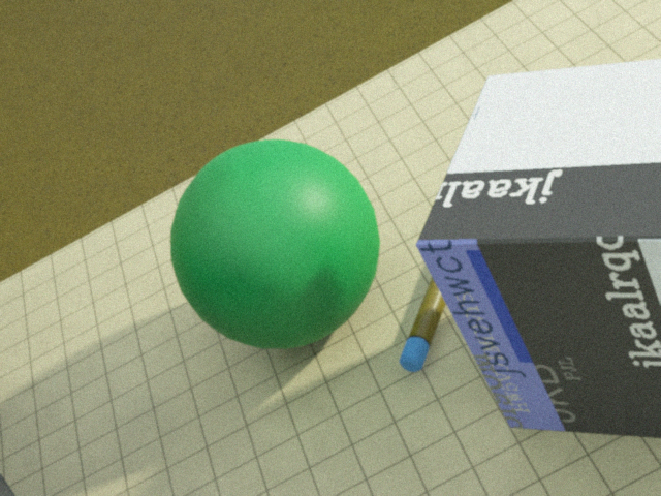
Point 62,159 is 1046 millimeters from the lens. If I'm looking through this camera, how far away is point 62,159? 1046 millimeters
